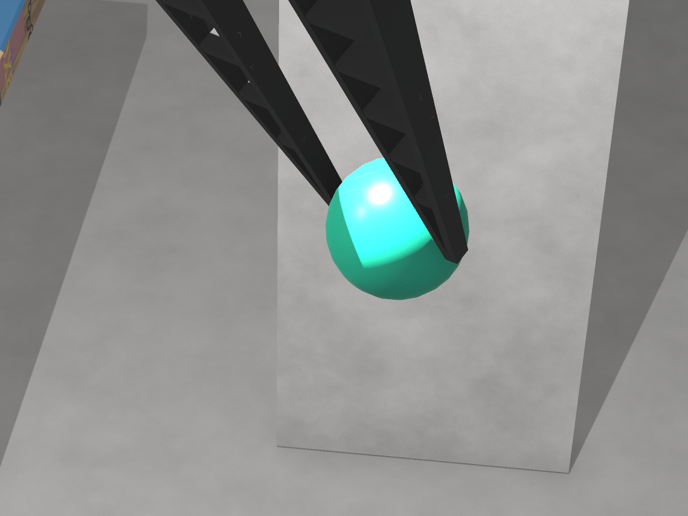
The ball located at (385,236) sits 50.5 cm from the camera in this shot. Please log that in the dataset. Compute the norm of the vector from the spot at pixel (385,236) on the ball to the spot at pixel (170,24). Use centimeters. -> 162.8 cm
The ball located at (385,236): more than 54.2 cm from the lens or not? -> No
